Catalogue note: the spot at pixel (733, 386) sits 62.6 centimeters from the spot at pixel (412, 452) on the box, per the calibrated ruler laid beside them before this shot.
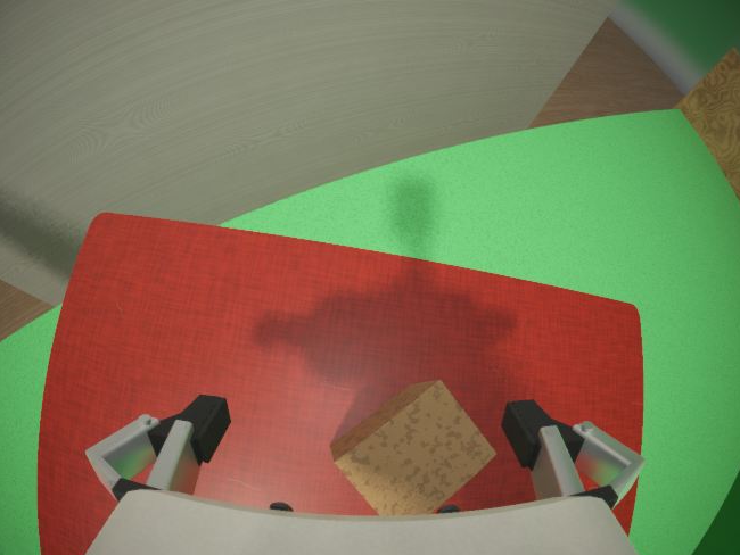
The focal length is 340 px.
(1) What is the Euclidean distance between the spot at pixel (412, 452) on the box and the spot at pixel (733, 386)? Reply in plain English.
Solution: 62.6 centimeters, as you mentioned.
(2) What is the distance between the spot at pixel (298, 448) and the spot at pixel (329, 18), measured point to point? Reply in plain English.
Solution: Straight line: 63.8 centimeters.
